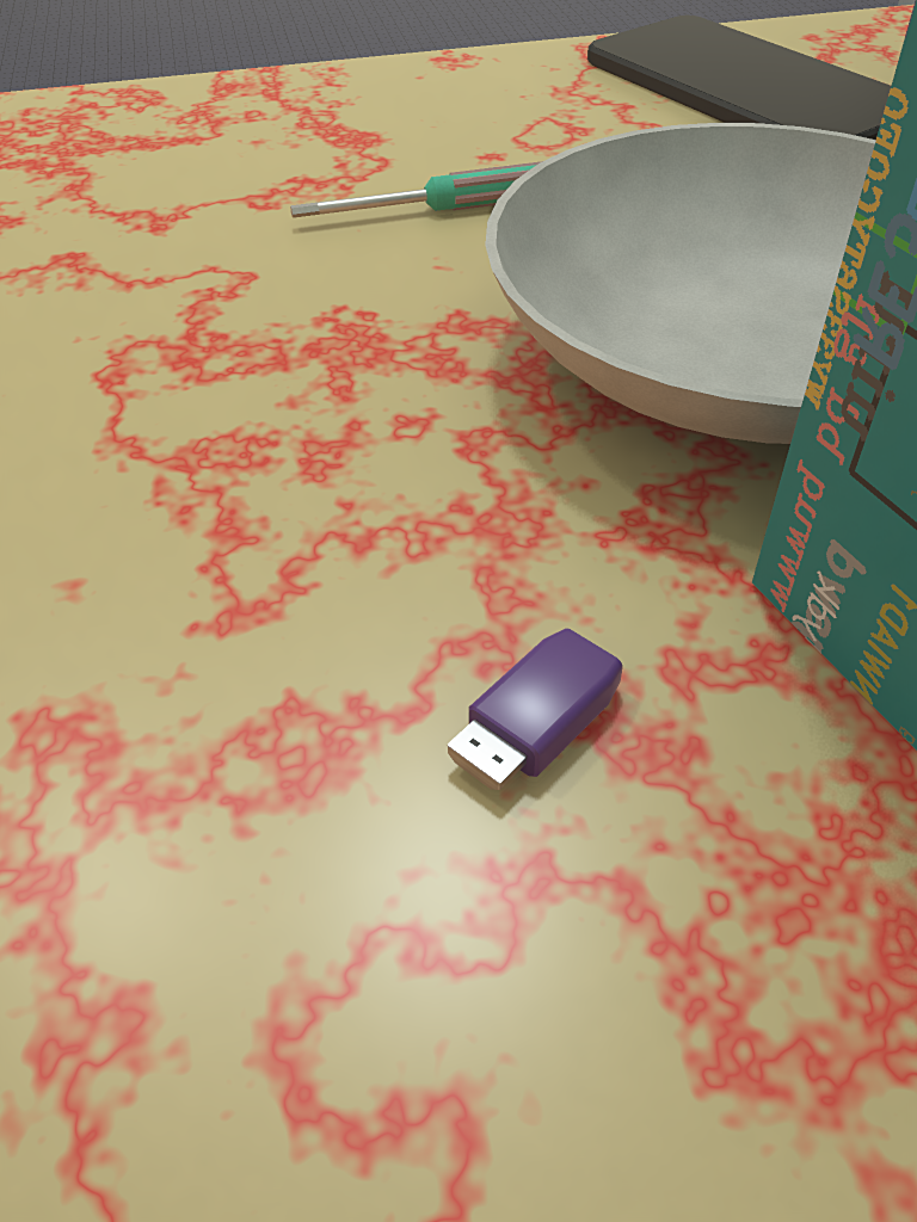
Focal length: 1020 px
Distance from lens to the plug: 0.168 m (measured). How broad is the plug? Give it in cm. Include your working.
Distance ~ 16.8 cm, as given
Edges: (502, 676), (568, 743)
Apparent size = sqrt((568 - 502)**2 + (743 - 676)**2) = 94 px
Physical size = distance * apparent size / focal length = 16.8 * 94 / 1020 = 1.5 cm
